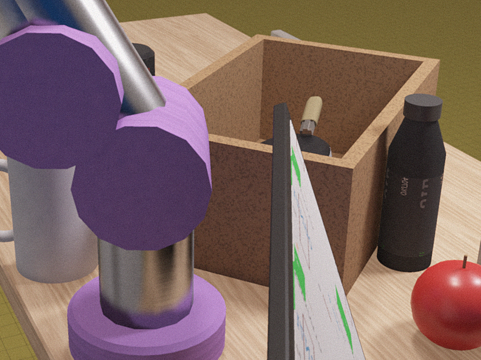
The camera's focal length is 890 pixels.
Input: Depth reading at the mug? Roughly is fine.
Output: about 28 inches
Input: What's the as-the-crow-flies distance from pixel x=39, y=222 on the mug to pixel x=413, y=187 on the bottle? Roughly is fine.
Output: about 12 inches
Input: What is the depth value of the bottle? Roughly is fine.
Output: about 29 inches
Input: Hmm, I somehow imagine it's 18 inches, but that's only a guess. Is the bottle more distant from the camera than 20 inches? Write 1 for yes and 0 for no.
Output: 1
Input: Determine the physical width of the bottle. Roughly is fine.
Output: about 2 inches
